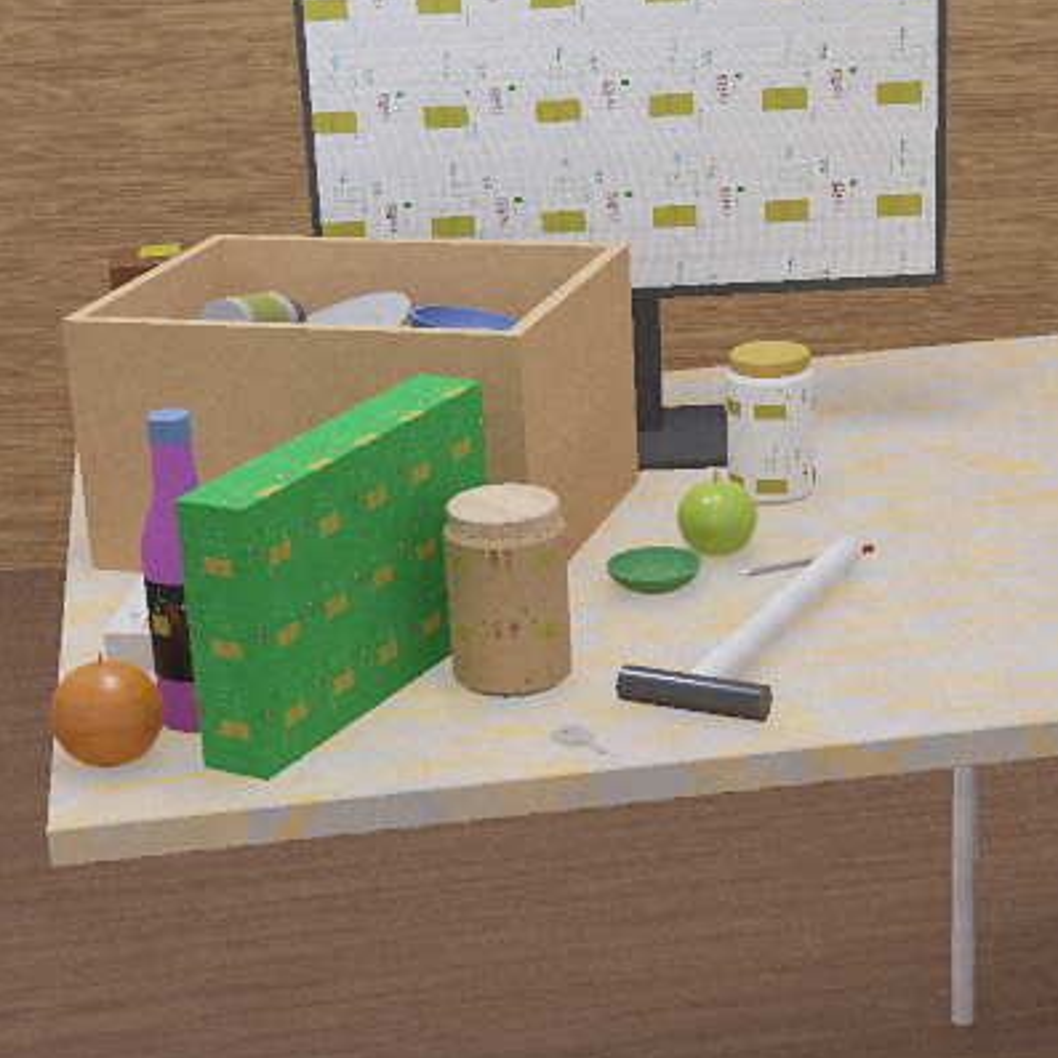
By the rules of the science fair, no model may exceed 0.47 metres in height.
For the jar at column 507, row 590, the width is 0.09 metres.
